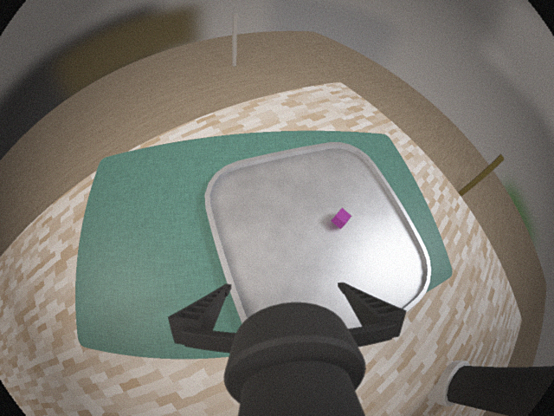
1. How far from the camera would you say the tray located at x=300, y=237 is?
269 mm
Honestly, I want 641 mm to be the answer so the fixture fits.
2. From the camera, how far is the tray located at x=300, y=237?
269 mm
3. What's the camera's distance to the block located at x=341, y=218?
268 mm
